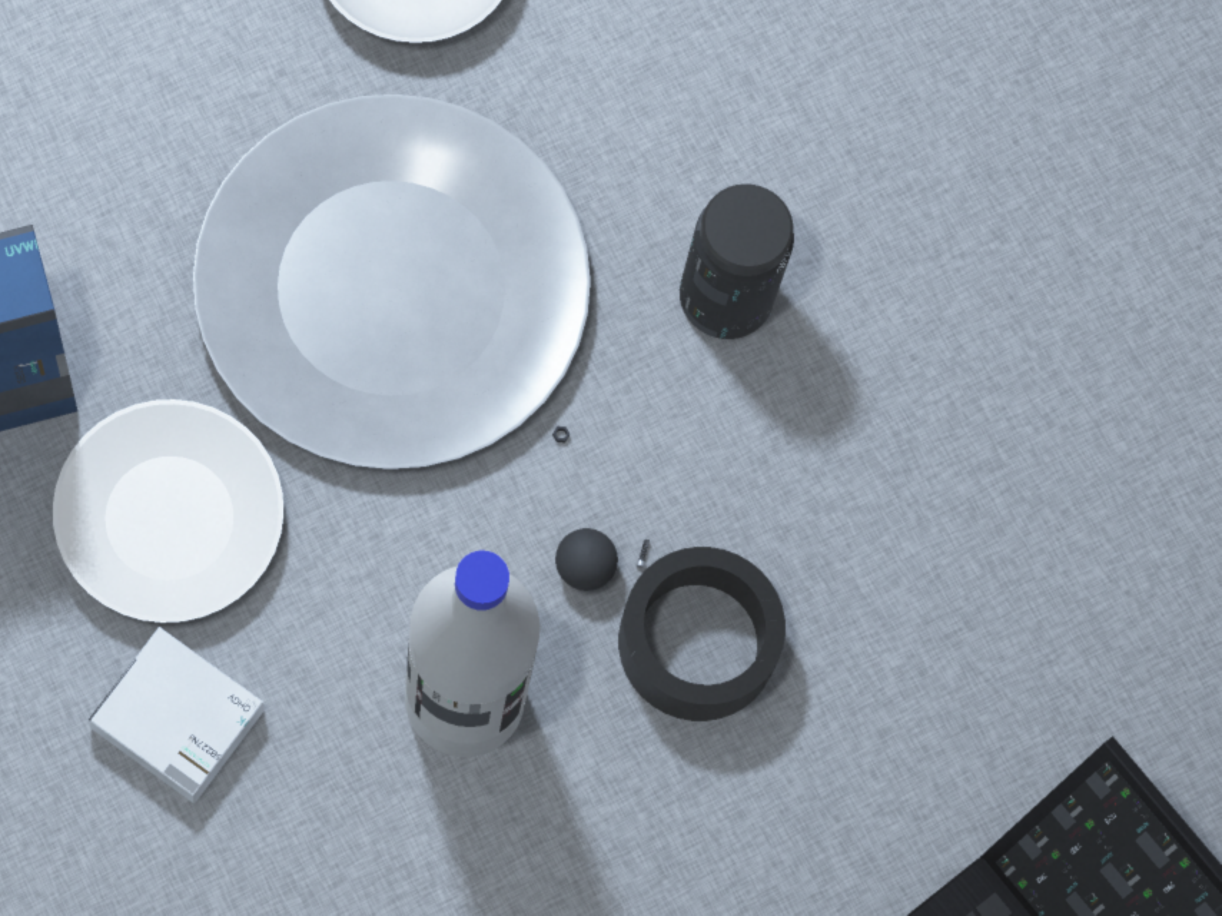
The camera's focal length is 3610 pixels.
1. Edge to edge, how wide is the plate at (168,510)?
0.15 metres
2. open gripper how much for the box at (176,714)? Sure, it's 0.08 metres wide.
0.08 metres
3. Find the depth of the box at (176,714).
2.15 metres
